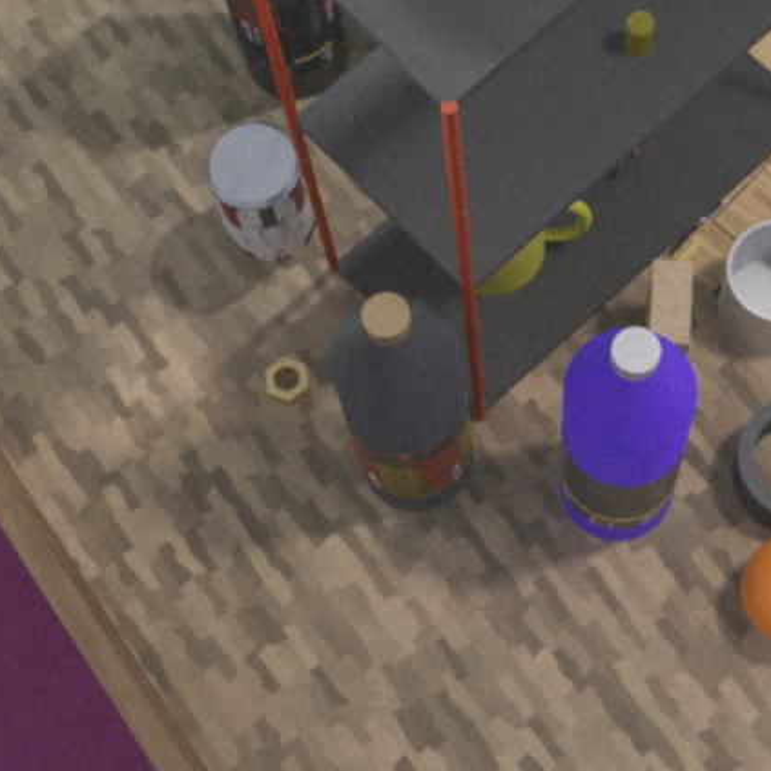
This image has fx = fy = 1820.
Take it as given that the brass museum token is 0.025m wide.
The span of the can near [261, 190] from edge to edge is 0.07m.
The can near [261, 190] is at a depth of 1.38m.
